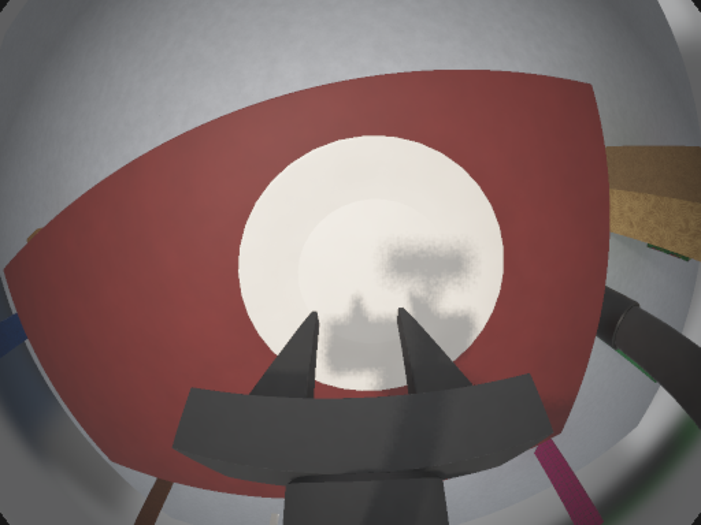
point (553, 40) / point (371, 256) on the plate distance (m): 1.892
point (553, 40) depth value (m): 0.862
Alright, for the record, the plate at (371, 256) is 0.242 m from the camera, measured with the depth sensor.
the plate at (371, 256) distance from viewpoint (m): 0.242
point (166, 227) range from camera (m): 0.235
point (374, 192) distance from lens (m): 0.224
